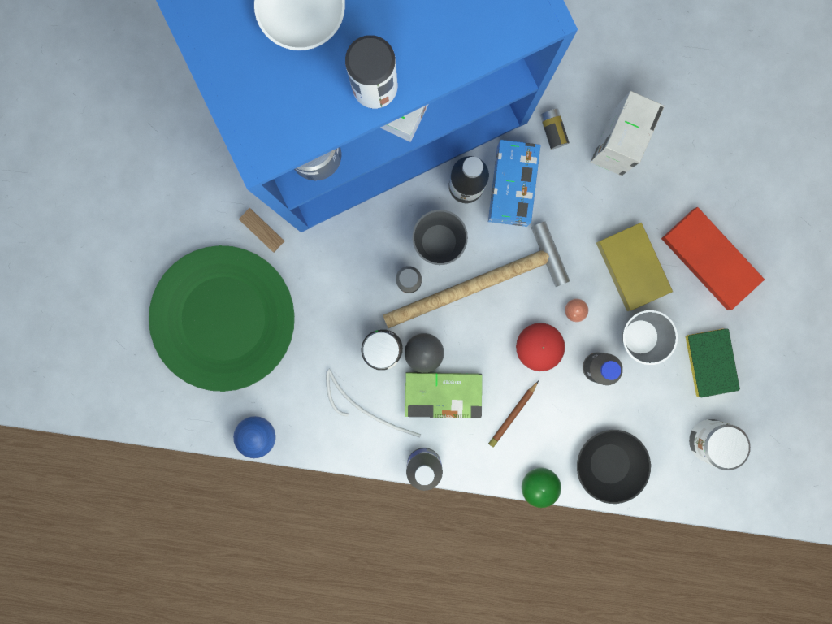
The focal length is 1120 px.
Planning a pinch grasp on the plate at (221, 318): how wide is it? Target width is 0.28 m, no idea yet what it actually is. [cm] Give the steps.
Depth ~ 188.7 cm
Edges: (170, 370), (272, 267)
Span in the image = sqrt((272 - 170)**2 + (370 - 267)**2) = 145 px
Actual span = depth * span in the image / focal length = 188.7 * 145 / 1120 = 24.4 cm
